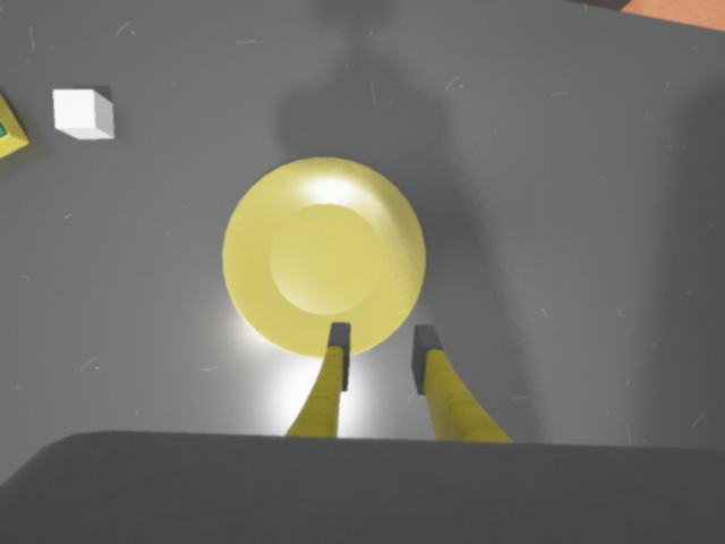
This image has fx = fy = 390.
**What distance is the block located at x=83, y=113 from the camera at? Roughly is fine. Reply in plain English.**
I'd say 15 inches.

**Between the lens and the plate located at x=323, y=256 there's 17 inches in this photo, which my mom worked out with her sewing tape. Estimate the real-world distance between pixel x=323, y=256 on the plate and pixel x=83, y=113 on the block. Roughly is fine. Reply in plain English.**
11 inches

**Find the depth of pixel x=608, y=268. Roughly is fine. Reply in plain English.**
18 inches.

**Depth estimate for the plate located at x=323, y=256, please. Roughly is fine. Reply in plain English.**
That's 17 inches.

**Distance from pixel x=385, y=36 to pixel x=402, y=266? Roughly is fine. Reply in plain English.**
Straight line: 10 inches.

